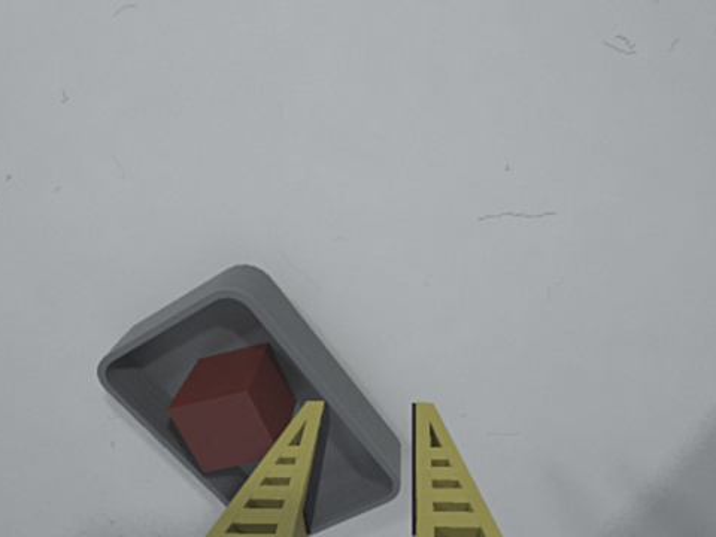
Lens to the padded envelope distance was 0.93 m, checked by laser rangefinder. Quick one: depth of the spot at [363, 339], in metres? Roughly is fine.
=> 0.22 m
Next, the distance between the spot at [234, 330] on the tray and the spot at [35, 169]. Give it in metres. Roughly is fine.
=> 0.09 m
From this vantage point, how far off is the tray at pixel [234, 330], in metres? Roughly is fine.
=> 0.22 m
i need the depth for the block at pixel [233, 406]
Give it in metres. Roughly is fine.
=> 0.19 m
